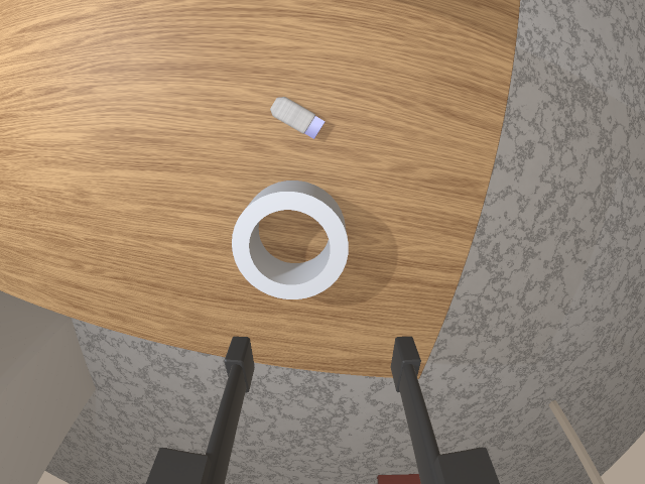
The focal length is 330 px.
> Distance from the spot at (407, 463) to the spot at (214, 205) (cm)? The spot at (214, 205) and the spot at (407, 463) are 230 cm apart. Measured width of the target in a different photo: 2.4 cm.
No need to estimate: it's 230 cm.
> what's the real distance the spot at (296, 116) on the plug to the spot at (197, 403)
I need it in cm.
Straight line: 182.9 cm.
